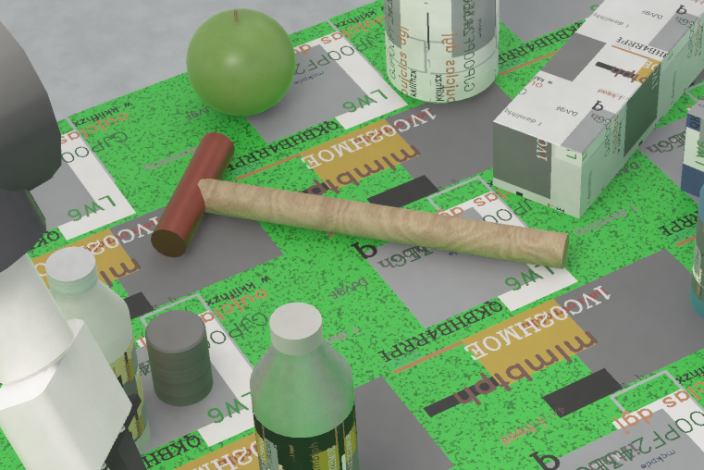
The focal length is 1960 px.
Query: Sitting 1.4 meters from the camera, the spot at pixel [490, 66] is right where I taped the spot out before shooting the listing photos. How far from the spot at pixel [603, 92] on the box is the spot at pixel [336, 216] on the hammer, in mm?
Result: 199 mm
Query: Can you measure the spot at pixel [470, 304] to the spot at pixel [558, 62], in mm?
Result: 196 mm
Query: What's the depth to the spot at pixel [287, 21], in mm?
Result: 2708 mm
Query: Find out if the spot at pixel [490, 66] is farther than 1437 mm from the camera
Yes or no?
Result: no
